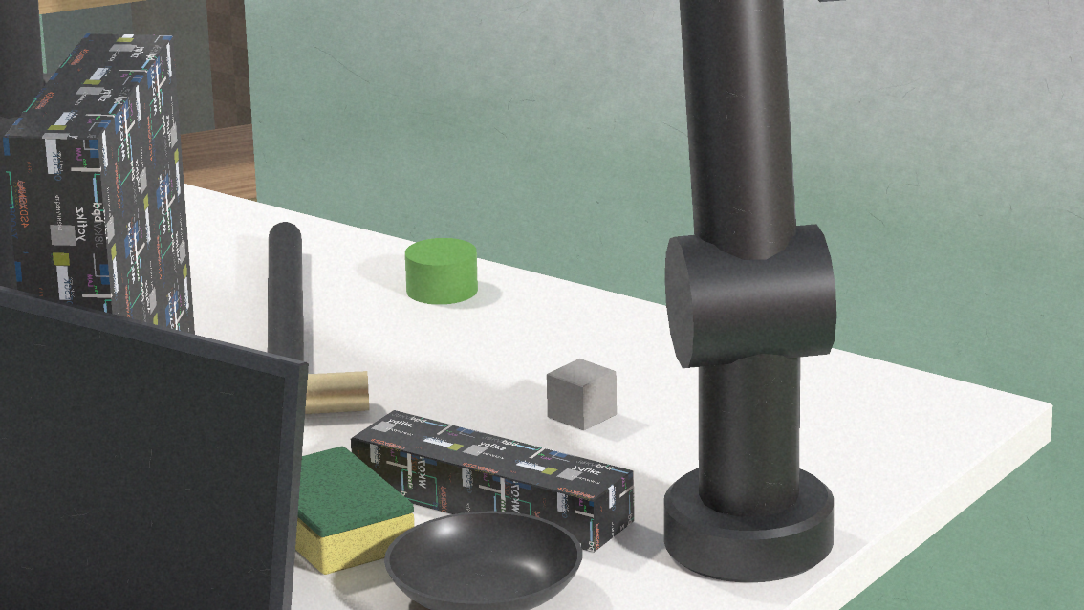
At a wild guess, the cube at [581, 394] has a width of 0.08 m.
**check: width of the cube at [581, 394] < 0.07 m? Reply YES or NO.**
YES

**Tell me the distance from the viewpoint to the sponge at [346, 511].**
Approximately 1.96 m

